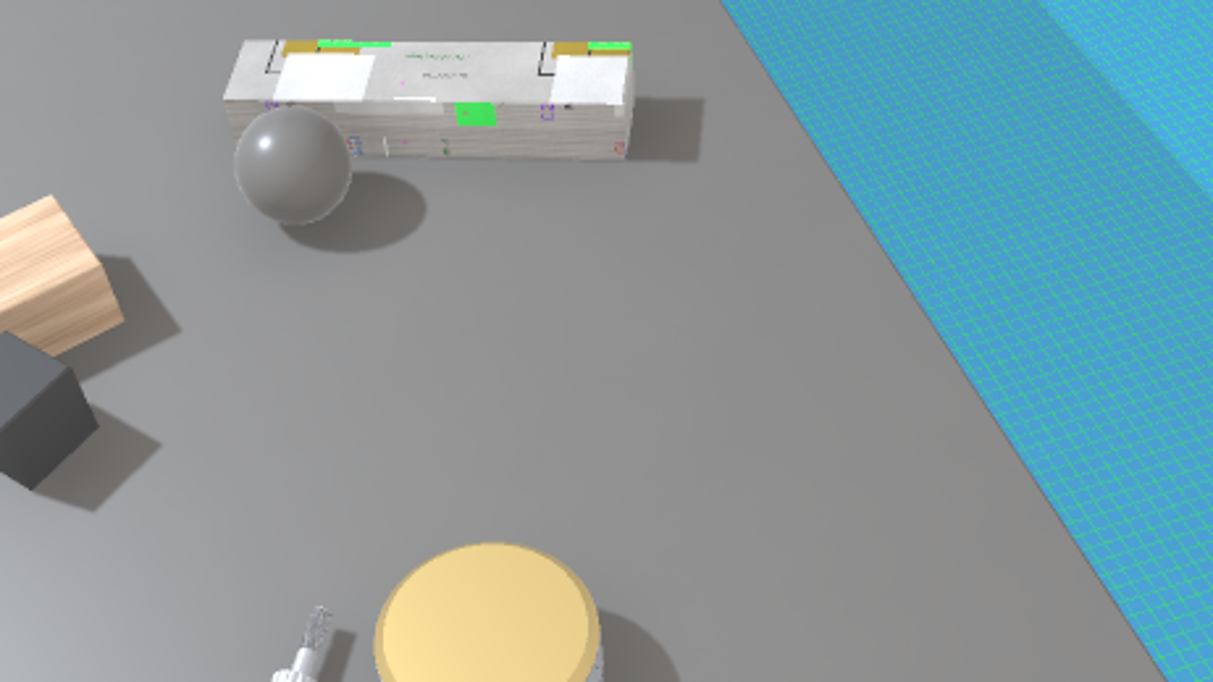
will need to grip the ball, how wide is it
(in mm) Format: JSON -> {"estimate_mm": 55}
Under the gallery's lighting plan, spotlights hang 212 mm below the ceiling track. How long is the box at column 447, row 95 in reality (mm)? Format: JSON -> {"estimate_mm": 205}
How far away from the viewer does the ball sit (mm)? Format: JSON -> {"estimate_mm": 761}
